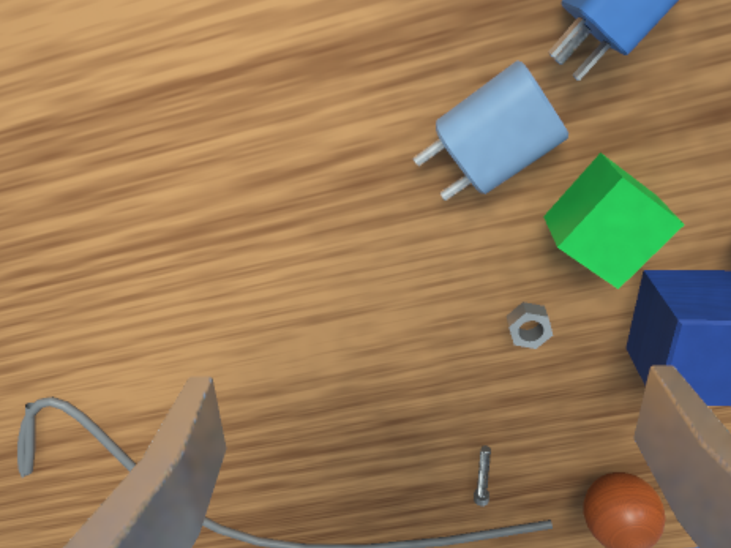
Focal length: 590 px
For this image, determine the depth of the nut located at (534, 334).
The camera depth at the nut located at (534, 334) is 29.1 cm.
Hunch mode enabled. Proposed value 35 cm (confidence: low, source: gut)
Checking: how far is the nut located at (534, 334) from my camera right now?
The range from the camera to the nut located at (534, 334) is 29.1 cm.
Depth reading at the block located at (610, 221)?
Seen from the camera, the block located at (610, 221) lies at a depth of 23.1 cm.
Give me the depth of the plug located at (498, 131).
The distance between the lens and the plug located at (498, 131) is 22.3 cm.
